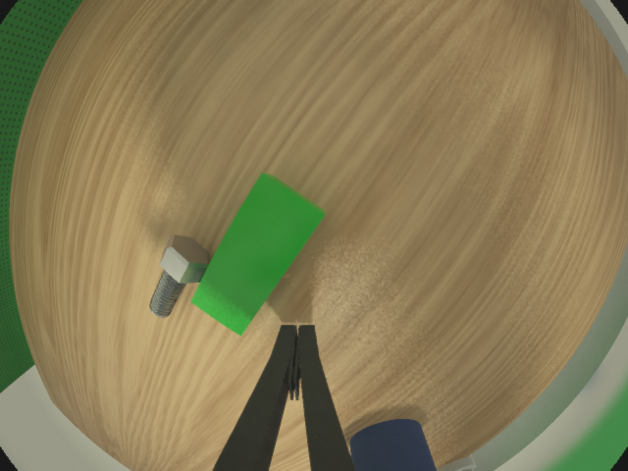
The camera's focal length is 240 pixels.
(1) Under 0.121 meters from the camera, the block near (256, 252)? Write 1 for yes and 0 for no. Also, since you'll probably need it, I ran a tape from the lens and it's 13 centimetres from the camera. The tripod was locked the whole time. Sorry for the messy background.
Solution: 0
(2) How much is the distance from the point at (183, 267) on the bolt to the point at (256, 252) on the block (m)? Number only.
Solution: 0.048
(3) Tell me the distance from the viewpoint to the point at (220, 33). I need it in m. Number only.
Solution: 0.122
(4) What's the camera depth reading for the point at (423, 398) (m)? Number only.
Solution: 0.184
